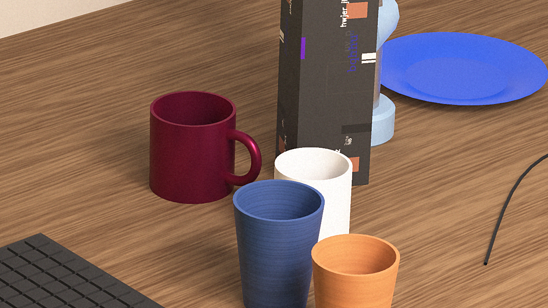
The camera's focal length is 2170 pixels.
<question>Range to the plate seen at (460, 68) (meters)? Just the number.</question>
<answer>2.35</answer>
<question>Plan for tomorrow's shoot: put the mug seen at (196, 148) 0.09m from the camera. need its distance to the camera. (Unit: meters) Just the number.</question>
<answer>2.03</answer>
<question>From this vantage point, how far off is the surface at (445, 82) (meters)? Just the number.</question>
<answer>2.31</answer>
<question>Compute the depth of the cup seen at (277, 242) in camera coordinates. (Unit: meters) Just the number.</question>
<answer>1.82</answer>
